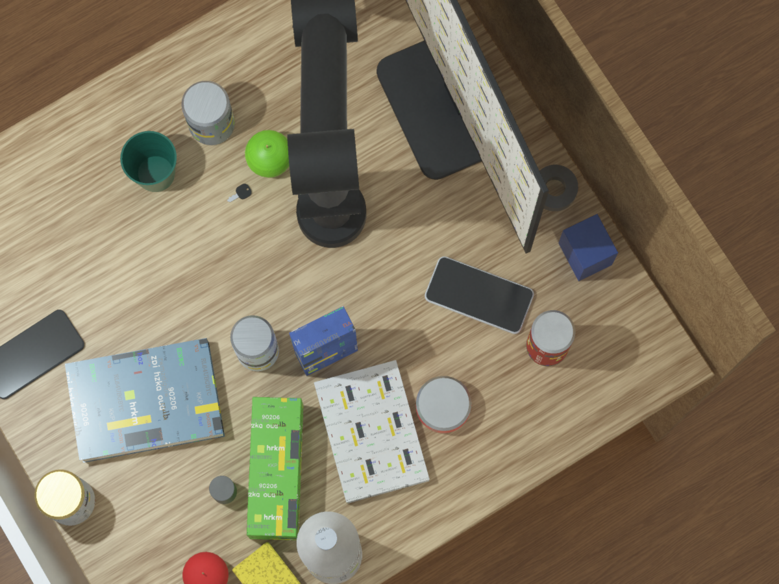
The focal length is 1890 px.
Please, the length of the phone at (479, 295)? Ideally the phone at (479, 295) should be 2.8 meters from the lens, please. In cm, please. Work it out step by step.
Distance from the camera ≈ 295.5 cm
Edges: (431, 277), (526, 313)
Span in pixels = √((526 − 431)² + (313 − 277)²) = 102 px
Physical span = distance from the camera × span in pixels / focal length = 295.5 × 102 / 1890 = 15.9 cm
